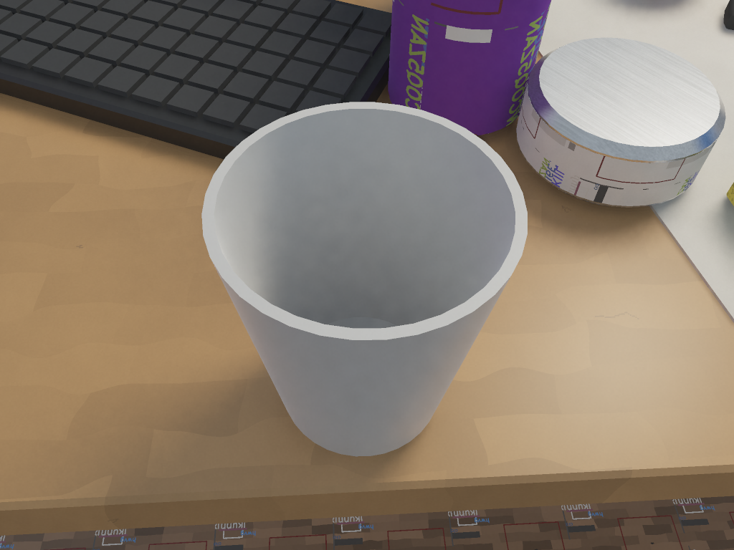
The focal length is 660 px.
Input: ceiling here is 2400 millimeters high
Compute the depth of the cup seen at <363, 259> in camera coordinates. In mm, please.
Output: 230 millimeters
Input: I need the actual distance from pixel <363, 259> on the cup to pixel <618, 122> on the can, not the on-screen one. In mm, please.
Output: 128 millimeters
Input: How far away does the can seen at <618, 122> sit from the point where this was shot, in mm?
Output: 274 millimeters
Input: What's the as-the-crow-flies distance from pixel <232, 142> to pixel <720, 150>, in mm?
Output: 231 millimeters
